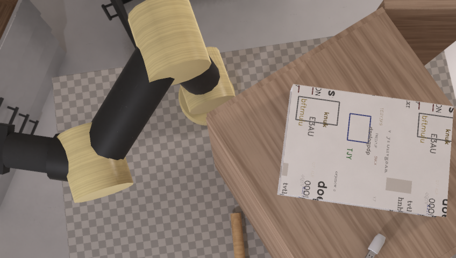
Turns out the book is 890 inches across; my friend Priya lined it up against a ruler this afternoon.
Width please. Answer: Roughly 5.4 inches. The 890 inches figure must have the wrong number or unit.
